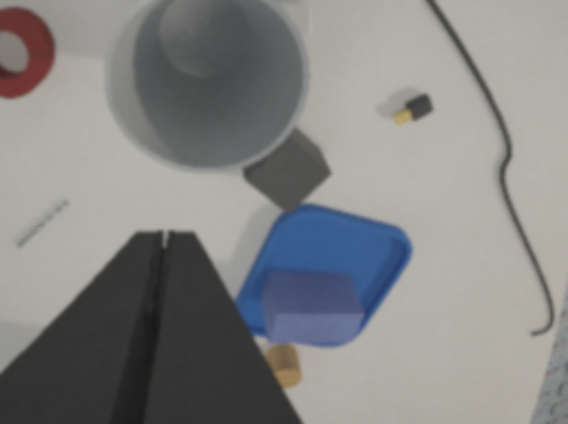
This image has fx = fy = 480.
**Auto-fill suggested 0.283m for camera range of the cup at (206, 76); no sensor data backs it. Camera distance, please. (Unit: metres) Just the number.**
0.297

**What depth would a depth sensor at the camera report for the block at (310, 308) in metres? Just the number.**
0.365

